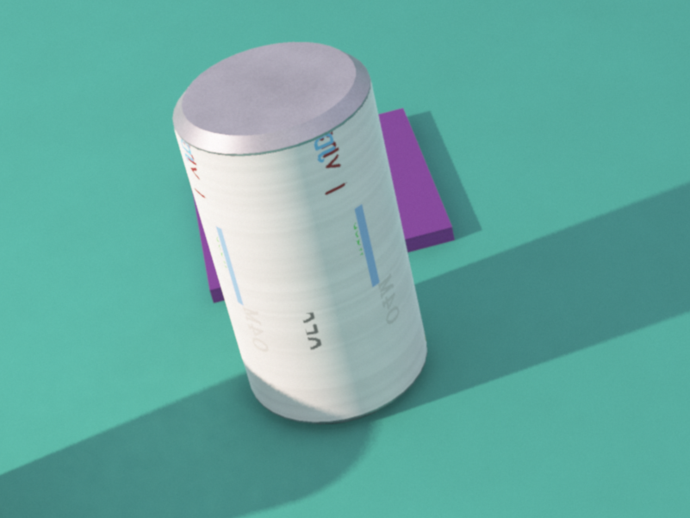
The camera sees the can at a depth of 53 cm.
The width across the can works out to 6 cm.
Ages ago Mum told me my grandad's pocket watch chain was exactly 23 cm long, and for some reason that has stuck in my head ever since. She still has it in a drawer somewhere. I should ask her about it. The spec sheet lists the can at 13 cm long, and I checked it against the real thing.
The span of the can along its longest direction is 13 cm.
